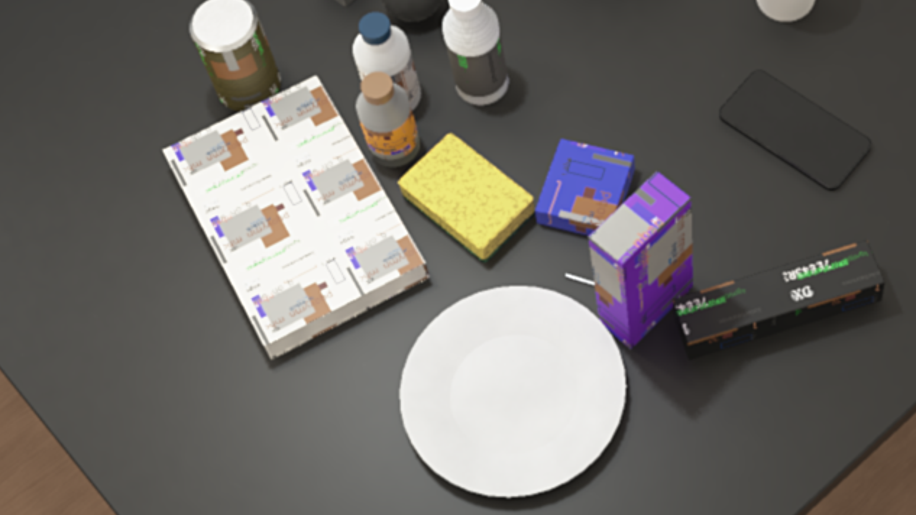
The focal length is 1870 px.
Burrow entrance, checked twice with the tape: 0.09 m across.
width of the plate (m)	0.21
